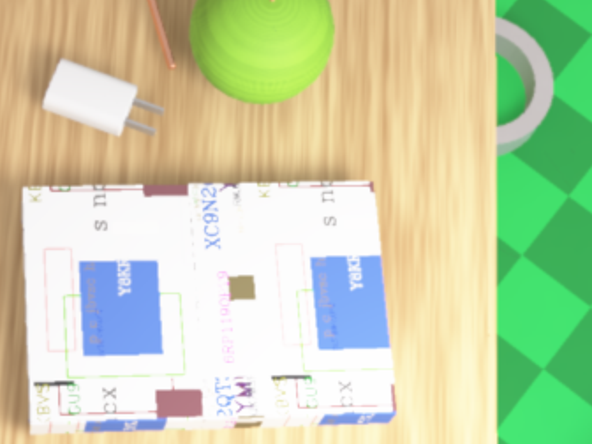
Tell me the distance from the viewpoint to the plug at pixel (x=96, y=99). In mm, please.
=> About 943 millimetres.
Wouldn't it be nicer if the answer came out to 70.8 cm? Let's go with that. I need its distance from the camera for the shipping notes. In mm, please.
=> About 943 millimetres.
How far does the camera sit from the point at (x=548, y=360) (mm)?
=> About 1279 millimetres.
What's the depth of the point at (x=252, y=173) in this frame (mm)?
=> About 960 millimetres.
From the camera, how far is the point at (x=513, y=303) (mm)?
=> About 1290 millimetres.
